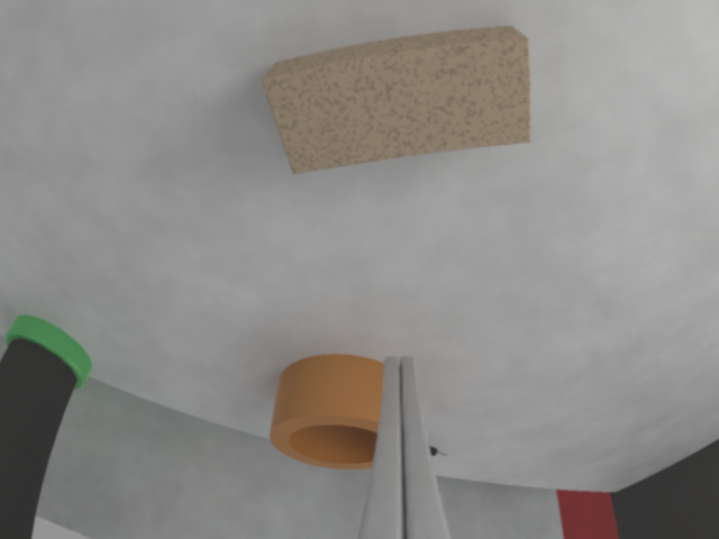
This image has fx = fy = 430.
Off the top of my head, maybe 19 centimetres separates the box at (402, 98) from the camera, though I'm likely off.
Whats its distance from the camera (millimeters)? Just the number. 143
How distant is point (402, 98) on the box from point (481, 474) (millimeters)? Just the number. 470
